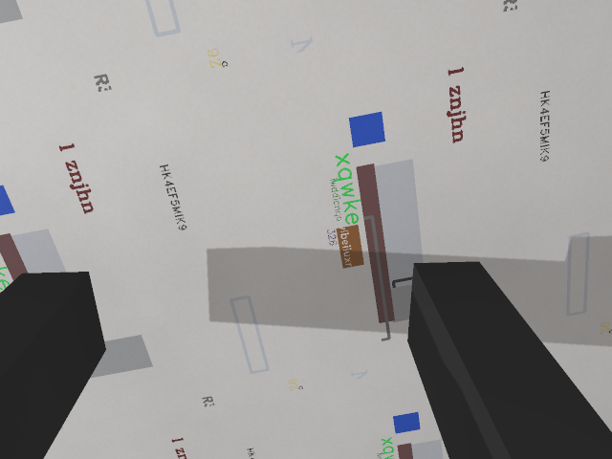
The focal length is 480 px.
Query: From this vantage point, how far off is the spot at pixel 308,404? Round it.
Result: 0.14 m from the camera.
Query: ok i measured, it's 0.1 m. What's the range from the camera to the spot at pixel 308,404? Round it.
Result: Using the given value, 0.1 m.
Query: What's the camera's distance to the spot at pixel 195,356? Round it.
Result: That's 0.09 m.
